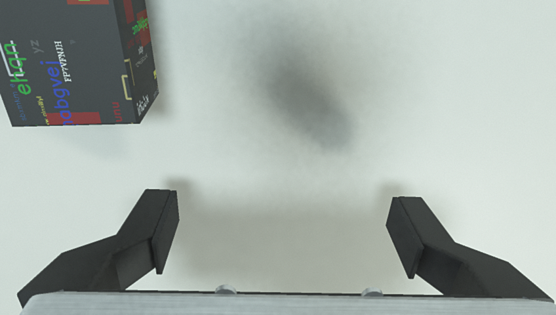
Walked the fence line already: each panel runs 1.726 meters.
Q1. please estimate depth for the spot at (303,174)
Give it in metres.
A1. Approx. 0.16 meters

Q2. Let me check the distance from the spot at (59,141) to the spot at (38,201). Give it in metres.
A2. Approx. 0.032 meters

